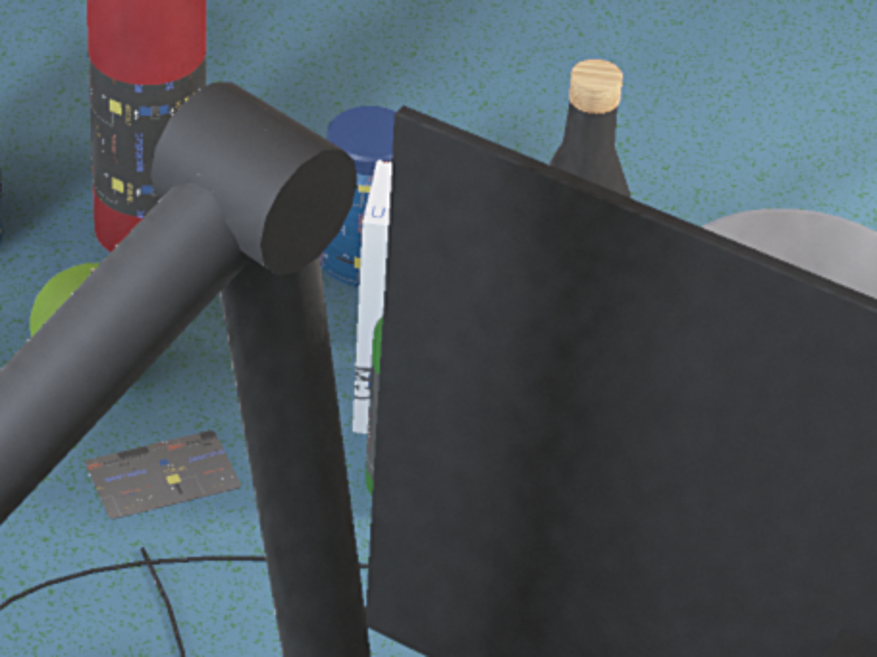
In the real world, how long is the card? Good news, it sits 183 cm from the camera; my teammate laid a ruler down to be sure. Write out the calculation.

Depth ≈ 183.0 cm (as stated)
Endpoints: (98, 490), (227, 458)
Size in pixels = √((227 − 98)² + (490 − 458)²) = 133 px
Focal length ≈ 2930 px
True size = depth × size in pixels ÷ focal length = 183.0 × 133 ÷ 2930 = 8.3 cm
